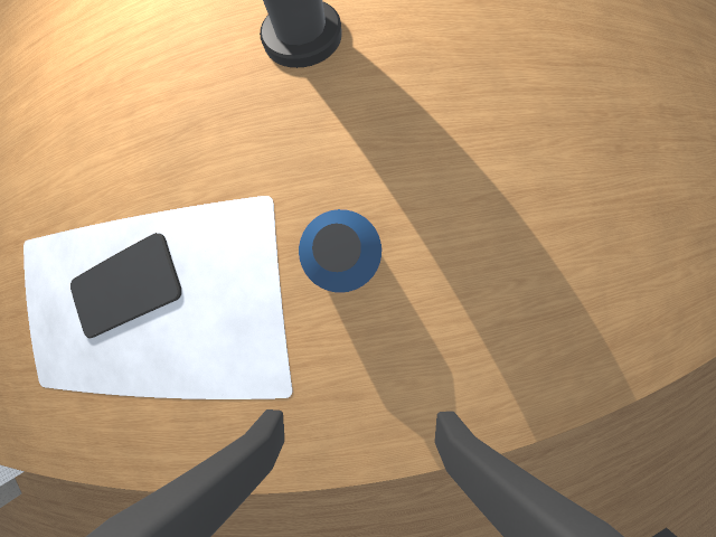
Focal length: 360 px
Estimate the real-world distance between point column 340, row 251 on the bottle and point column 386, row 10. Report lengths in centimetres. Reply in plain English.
Estimated: 32 cm.
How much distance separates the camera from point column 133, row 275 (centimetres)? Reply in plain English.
Around 33.6 cm.
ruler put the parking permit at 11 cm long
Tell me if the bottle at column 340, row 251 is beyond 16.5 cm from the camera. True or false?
True
